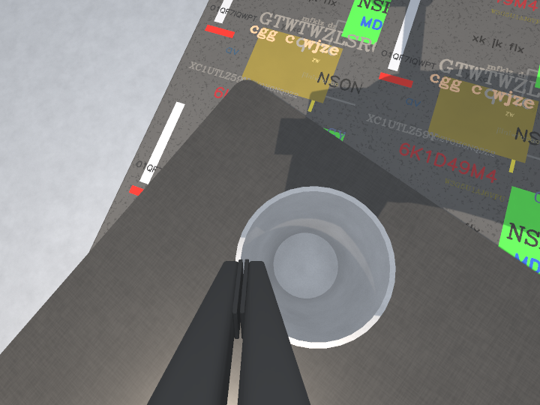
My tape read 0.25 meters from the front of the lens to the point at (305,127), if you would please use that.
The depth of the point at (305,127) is 0.25 meters.
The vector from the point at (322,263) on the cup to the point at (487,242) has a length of 0.12 meters.
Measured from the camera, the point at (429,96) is 0.25 meters away.
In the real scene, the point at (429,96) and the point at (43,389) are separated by 0.37 meters, point to point.
